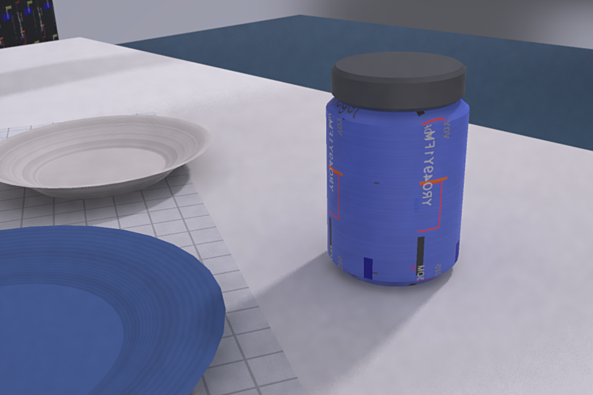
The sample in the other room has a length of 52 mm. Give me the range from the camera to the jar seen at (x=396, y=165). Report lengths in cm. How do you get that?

Physical size ≈ 11.3 cm
Edge pixels: (397, 52), (397, 286)
Size in pixels = 286 − 52 = 234 px
Focal length ≈ 670 px
Depth = focal length × physical size / size in pixels = 670 × 11.3 / 234 = 32.4 cm
